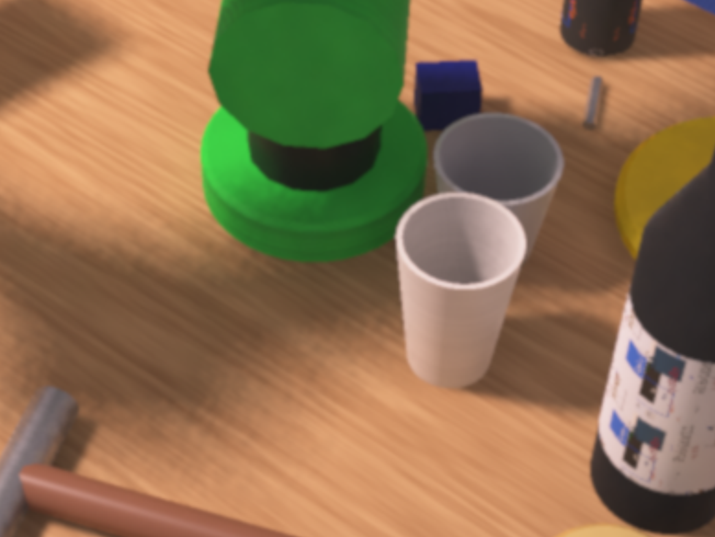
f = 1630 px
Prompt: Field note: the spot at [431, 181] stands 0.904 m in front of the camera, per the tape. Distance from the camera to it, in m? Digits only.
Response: 0.904

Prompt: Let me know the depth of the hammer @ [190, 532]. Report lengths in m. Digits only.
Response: 0.73

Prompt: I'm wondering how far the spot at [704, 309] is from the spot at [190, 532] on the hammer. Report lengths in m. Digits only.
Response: 0.25

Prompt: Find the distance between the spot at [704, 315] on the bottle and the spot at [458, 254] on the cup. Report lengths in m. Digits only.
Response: 0.184

